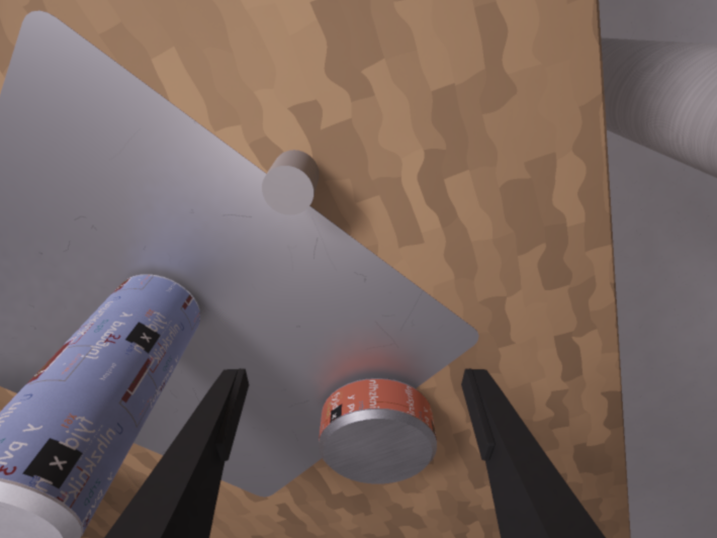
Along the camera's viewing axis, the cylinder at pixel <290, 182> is 18 centimetres out.
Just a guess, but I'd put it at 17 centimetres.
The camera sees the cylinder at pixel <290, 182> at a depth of 18 centimetres.
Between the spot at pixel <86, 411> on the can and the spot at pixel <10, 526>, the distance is 4 centimetres.
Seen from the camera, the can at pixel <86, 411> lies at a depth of 16 centimetres.
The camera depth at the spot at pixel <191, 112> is 19 centimetres.
